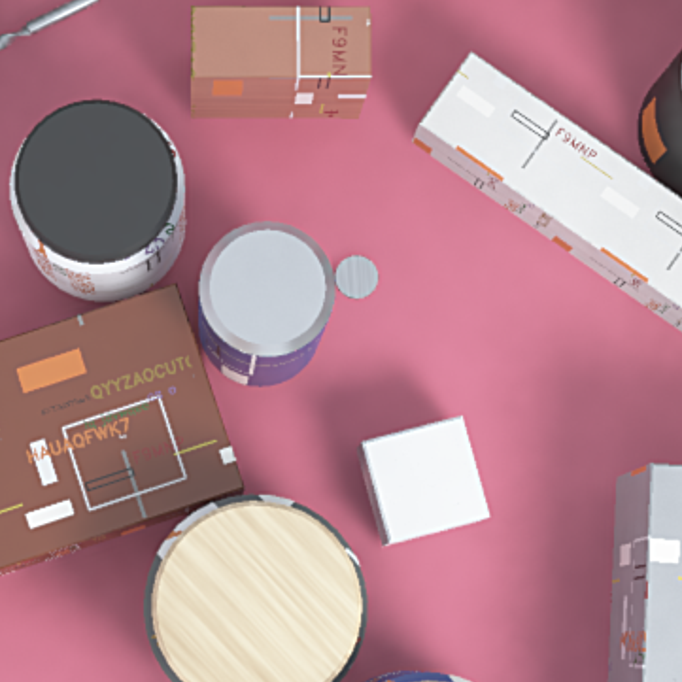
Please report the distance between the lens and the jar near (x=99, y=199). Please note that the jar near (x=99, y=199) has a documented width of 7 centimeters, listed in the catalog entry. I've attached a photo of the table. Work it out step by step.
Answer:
Actual size ≈ 7.0 cm (your figure)
Edge pixels: (12, 201), (184, 201)
Size in the image = 184 - 12 = 172 px
Focal length ≈ 2780 px
Distance = focal length × actual size / size in the image = 2780 × 7.0 / 172 = 113.1 cm
